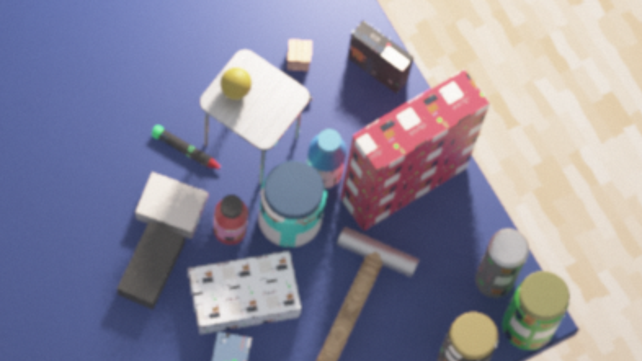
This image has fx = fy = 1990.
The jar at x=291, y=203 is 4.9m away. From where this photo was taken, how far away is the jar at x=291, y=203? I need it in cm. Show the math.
Depth: about 490.0 cm (given)
So the depth is 490.0 cm.
